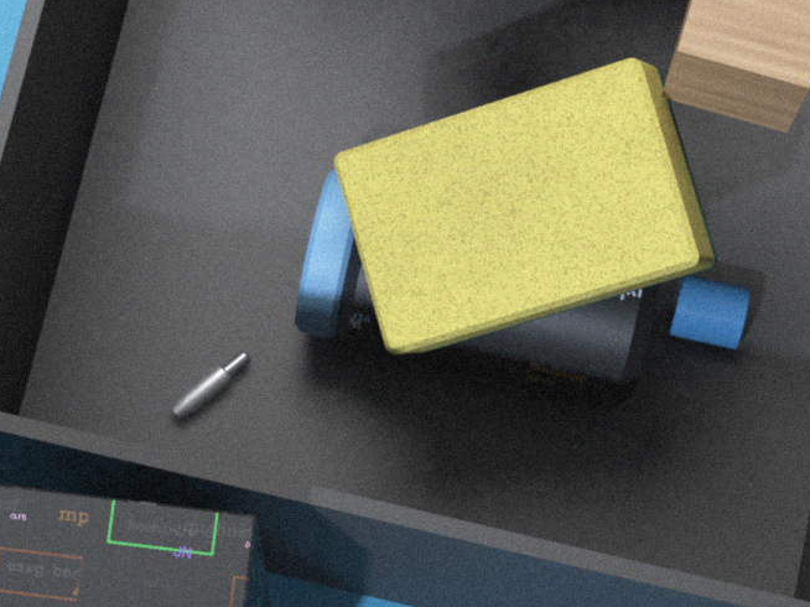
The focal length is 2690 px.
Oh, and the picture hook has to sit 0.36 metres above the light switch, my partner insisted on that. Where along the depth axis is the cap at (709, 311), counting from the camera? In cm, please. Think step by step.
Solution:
Actual size ~ 2.6 cm
Opposite edges: (673, 303), (744, 318)
Size in pixels = sqrt((744 - 673)**2 + (318 - 303)**2) = 73 px
Distance from the camera = focal length * actual size / size in pixels = 2690 * 2.6 / 73 = 95.8 cm
